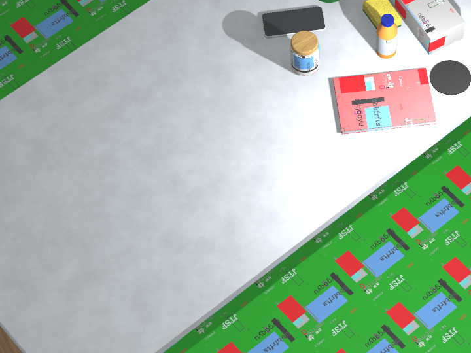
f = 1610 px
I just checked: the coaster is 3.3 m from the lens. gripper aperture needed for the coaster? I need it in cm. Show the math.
Depth = 330.0 cm (given)
Opposite edges: (430, 77), (470, 77)
Apparent span = 470 - 430 = 40 px
Real span = depth · apparent span / focal length = 330.0 · 40 / 1610 = 8.2 cm
